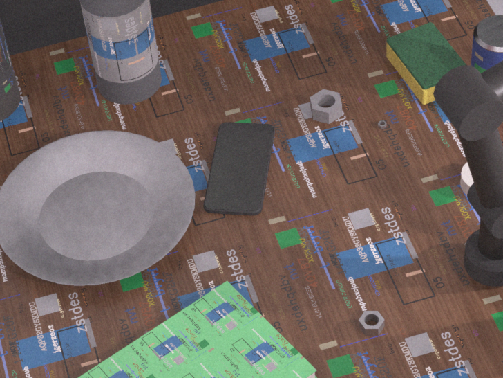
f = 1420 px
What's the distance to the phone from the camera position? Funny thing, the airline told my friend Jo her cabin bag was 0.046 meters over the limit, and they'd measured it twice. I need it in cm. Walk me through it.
Actual size ≈ 7.3 cm
Edge pixels: (211, 163), (267, 173)
Size in pixels = sqrt((267 - 211)^2 + (173 - 163)^2) = 57 px
Depth = focal length * actual size / size in pixels = 1420 * 7.3 / 57 = 181.9 cm
